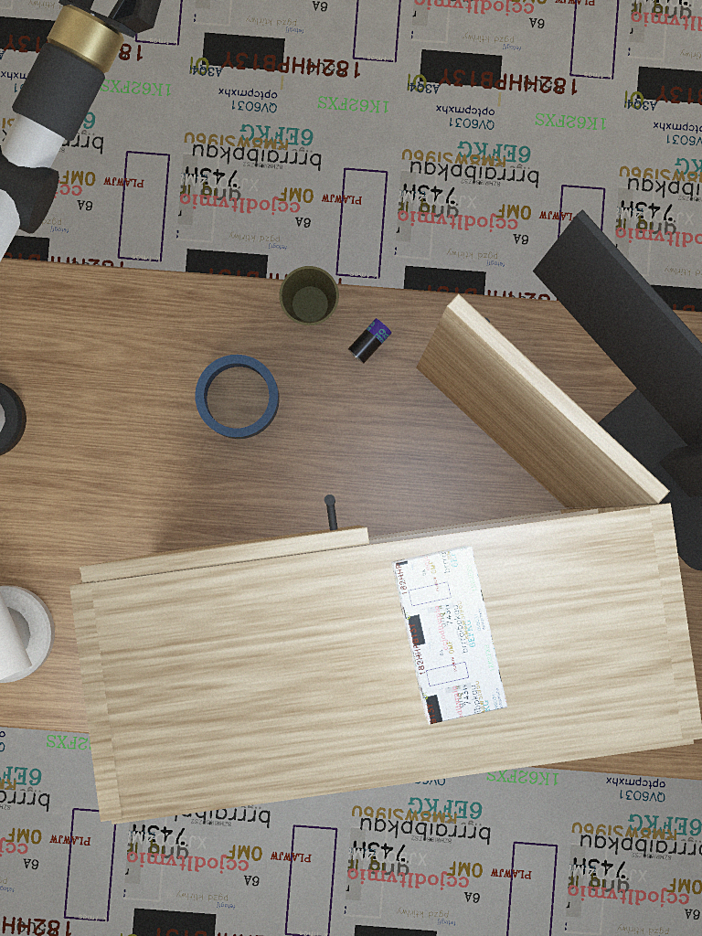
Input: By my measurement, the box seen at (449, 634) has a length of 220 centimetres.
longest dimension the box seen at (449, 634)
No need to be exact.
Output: That 220 centimetres doesn't fit this picture. I'd estimate 13 centimetres.
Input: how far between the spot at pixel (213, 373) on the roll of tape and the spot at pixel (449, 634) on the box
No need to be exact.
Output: 71 centimetres
